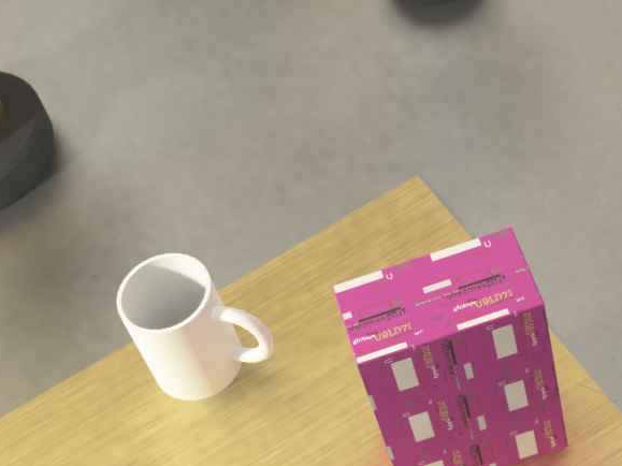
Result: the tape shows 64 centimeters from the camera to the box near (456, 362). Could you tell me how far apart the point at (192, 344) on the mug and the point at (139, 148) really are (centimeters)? 19.4
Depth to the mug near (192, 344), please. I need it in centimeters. 74.3
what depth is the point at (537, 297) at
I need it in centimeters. 62.5
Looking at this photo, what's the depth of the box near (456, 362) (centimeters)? 64
